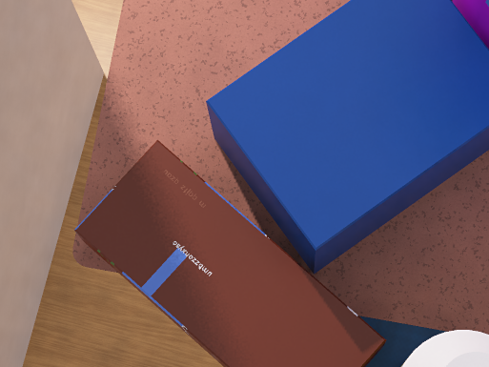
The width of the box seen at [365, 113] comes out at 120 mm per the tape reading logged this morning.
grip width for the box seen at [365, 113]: 120 mm
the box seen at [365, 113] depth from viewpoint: 556 mm
